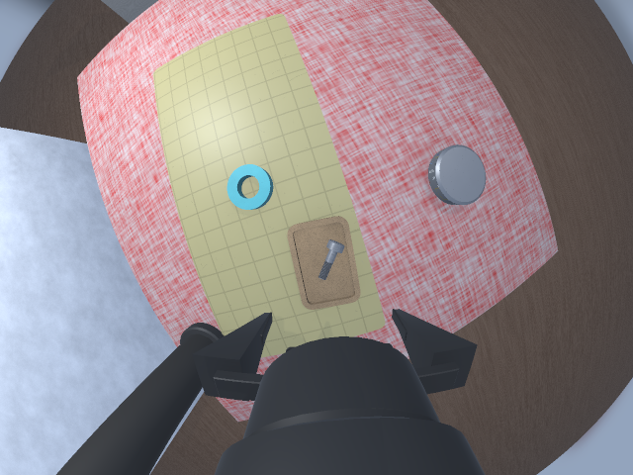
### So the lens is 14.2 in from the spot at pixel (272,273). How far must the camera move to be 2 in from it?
It works out to 12.2 in.

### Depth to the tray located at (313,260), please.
That's 13.9 in.

